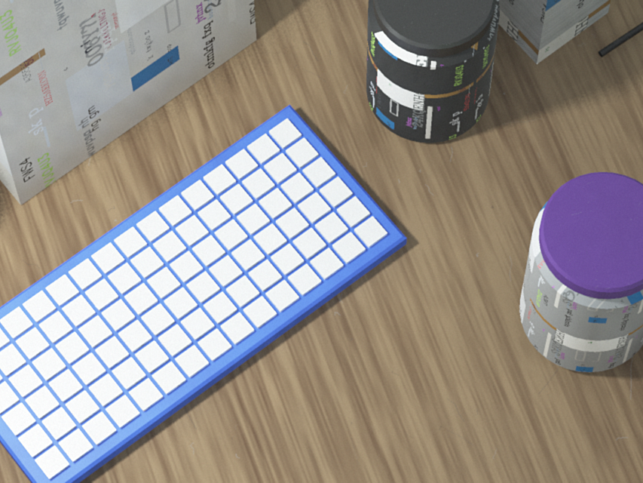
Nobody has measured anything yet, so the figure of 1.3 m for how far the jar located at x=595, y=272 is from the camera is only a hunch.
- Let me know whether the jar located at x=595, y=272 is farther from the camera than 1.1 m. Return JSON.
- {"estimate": true}
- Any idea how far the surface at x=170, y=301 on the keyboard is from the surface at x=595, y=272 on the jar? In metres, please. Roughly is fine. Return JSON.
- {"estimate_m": 0.3}
